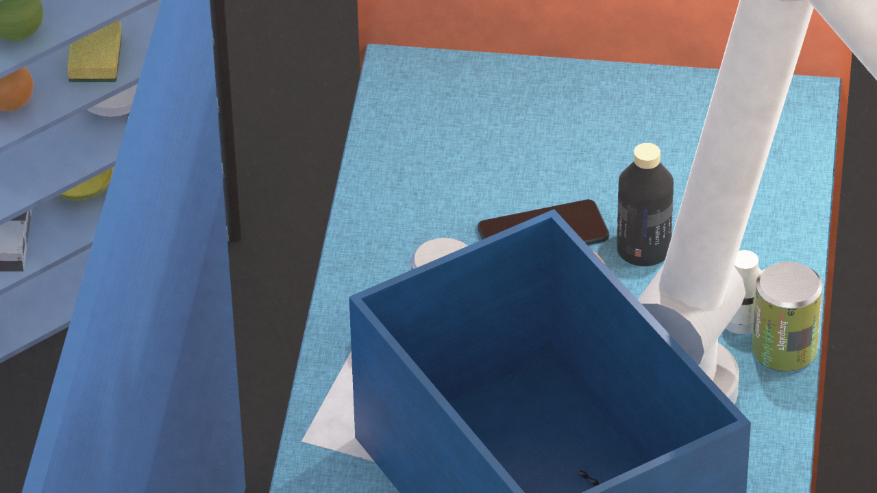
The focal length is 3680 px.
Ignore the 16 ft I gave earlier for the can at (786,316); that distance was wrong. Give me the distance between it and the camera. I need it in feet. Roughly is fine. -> The range from the camera to the can at (786,316) is 13 ft.
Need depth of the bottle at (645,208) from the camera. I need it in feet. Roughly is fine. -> The camera sees the bottle at (645,208) at a depth of 14 ft.
